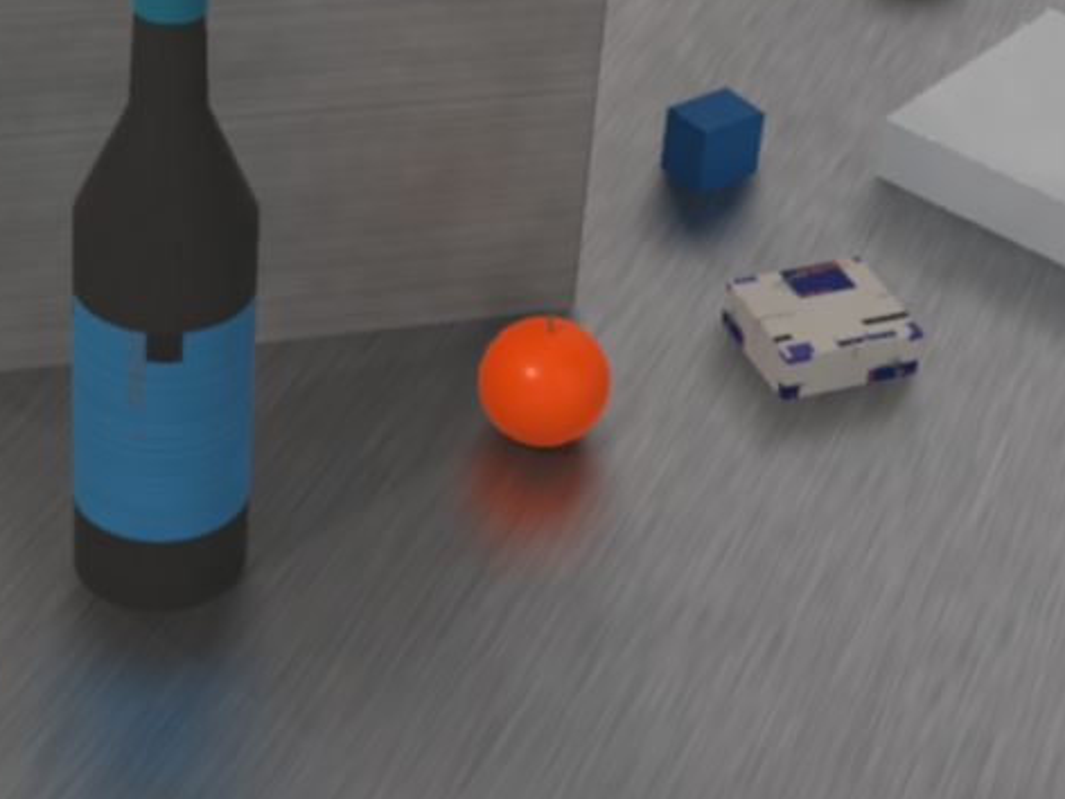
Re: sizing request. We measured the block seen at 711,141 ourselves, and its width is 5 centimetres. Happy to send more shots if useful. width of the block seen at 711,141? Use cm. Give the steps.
Actual size = 5.0 cm (given)
No estimate is needed, so the answer is 5.0 cm.
